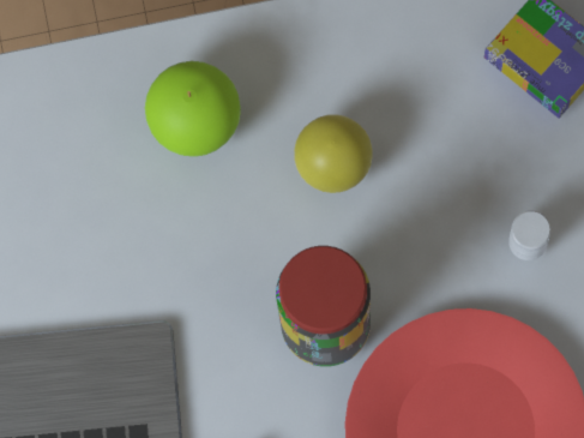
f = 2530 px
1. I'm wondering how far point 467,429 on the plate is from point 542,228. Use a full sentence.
The Euclidean distance from point 467,429 on the plate to point 542,228 measures 18 cm.
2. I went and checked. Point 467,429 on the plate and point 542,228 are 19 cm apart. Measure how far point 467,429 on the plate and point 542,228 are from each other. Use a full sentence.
Measured point to point, point 467,429 on the plate and point 542,228 are 19 cm apart.
